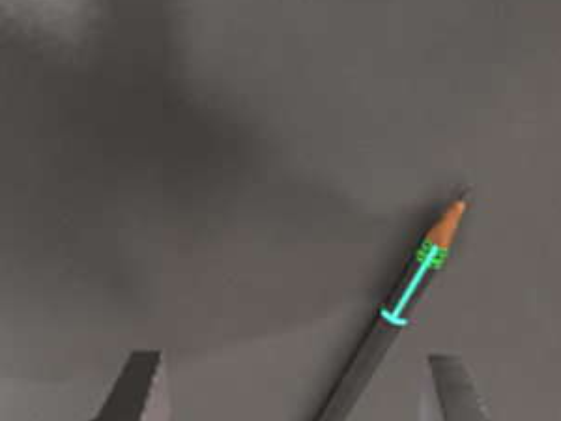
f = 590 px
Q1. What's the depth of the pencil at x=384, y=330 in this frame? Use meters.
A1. 0.161 meters

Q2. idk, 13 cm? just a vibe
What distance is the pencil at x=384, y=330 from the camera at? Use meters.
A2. 0.161 meters

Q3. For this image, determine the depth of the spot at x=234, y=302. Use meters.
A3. 0.147 meters

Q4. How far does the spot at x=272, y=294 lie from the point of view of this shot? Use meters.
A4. 0.149 meters

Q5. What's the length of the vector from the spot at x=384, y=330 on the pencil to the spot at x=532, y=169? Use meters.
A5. 0.06 meters

